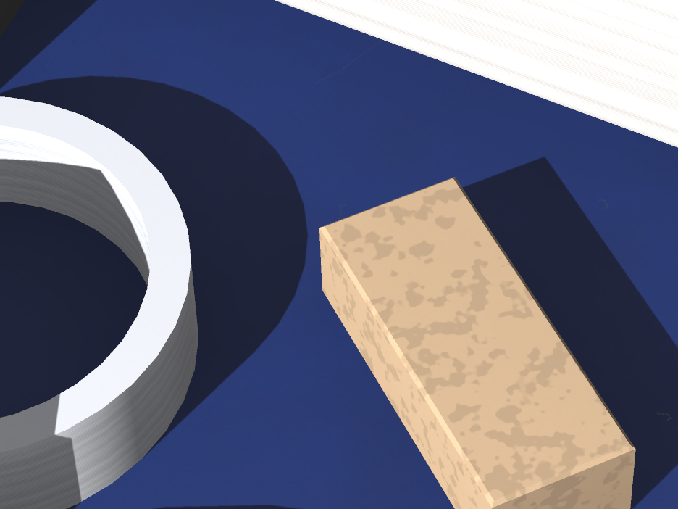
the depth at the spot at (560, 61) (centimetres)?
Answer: The camera sees the spot at (560, 61) at a depth of 62.1 centimetres.
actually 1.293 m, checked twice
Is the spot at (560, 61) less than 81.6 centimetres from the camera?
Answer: No.
